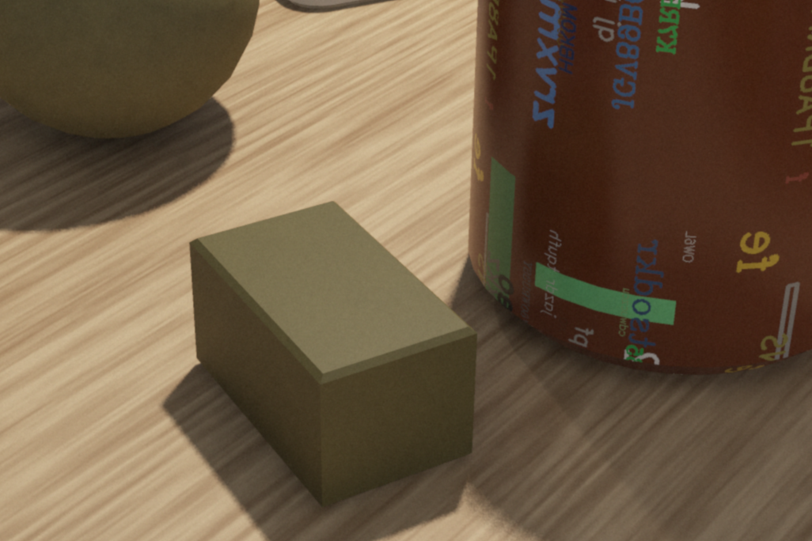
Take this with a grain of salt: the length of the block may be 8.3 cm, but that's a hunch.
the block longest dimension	5.5 cm
